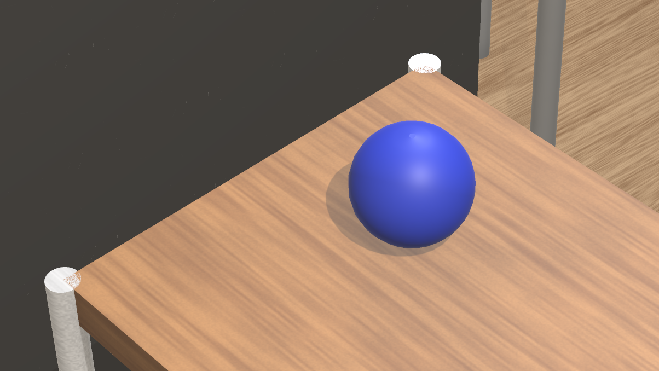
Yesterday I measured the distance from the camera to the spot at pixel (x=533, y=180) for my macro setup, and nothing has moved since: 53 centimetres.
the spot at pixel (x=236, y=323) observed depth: 49.2 centimetres.
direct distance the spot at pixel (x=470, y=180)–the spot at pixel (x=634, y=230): 4.9 centimetres.
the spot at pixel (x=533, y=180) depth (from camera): 53 centimetres.
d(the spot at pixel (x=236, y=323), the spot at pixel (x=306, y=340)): 1.9 centimetres.
